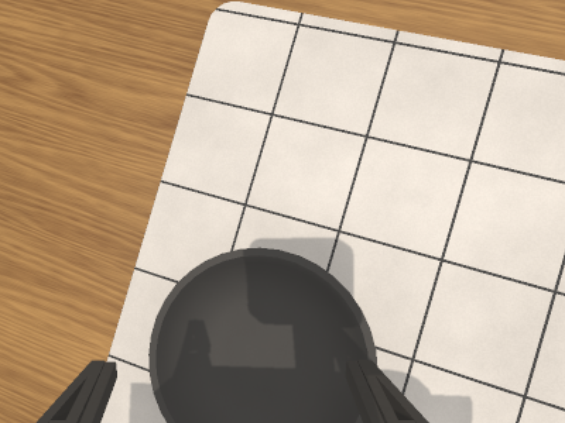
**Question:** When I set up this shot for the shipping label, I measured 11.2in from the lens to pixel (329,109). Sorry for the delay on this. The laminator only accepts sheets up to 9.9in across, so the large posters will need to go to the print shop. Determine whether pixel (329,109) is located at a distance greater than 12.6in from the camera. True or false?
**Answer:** false

